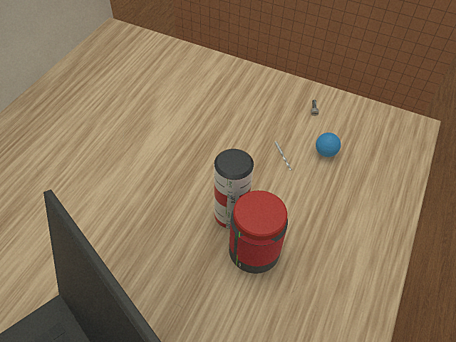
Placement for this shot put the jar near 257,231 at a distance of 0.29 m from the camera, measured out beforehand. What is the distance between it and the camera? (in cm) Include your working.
Distance = 29.0 cm (given)
So the depth is 29.0 cm.
